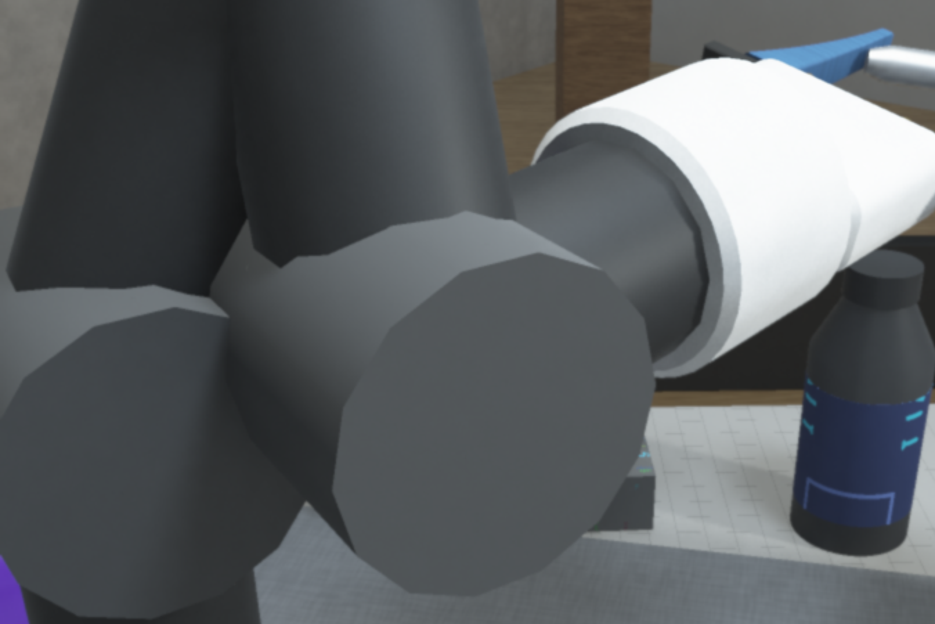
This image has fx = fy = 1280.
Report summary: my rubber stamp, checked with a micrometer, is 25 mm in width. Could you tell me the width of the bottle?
about 49 mm

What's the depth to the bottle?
about 506 mm

